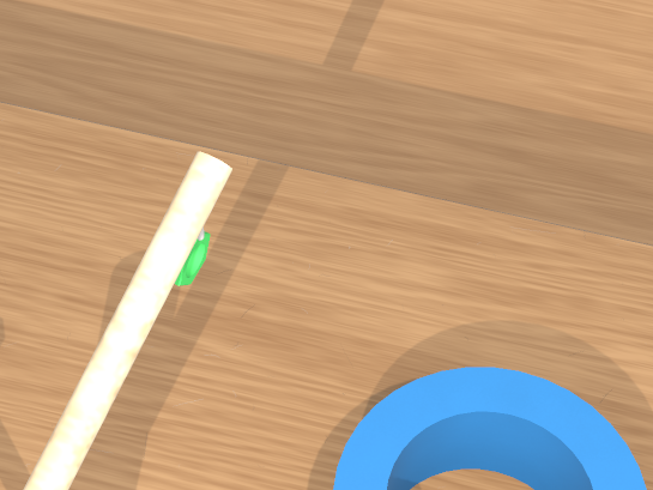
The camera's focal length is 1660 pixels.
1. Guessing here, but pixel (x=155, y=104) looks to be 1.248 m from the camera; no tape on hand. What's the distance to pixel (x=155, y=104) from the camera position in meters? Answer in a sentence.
In camera coordinates, pixel (x=155, y=104) has a depth of 1.077 m.
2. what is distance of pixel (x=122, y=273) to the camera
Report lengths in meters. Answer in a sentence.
In camera coordinates, pixel (x=122, y=273) has a depth of 0.71 m.
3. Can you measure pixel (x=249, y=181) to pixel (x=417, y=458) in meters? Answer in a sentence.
The Euclidean distance from pixel (x=249, y=181) to pixel (x=417, y=458) measures 0.165 m.
